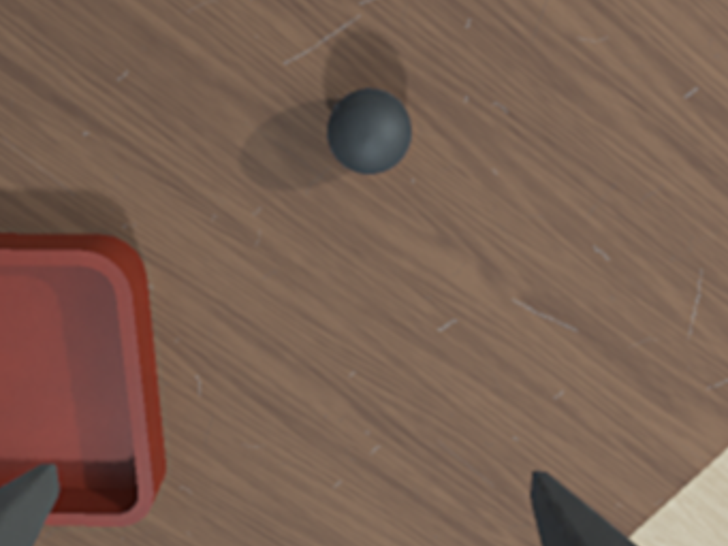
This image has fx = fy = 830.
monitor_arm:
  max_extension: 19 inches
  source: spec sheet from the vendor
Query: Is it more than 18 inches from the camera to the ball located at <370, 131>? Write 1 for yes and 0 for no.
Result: 0
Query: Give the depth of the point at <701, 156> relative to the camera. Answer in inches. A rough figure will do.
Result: Approximately 16 inches.
